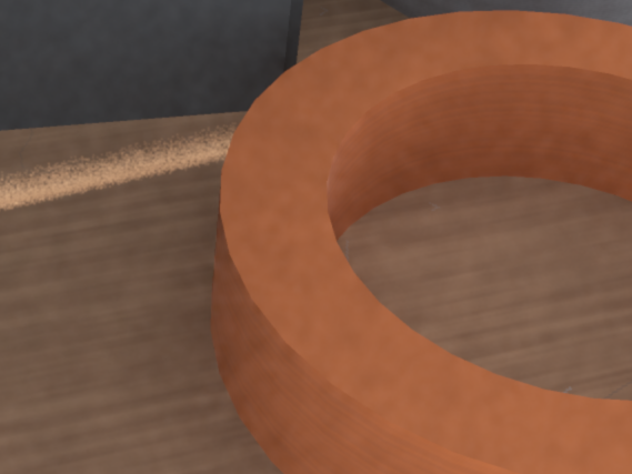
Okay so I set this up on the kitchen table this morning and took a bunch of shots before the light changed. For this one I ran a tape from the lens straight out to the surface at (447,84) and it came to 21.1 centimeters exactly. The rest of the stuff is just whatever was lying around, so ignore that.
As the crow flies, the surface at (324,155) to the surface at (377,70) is 1.9 centimeters.
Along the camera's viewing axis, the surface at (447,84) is 21.1 centimeters out.
